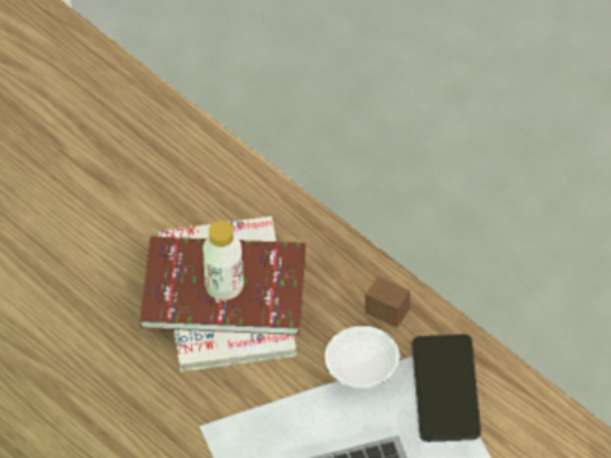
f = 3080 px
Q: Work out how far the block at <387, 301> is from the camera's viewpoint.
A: That's 3.7m.
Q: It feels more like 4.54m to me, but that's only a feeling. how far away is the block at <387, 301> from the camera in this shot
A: 3.7m or so.
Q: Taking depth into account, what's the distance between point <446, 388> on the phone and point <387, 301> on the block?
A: Just about 0.13m.
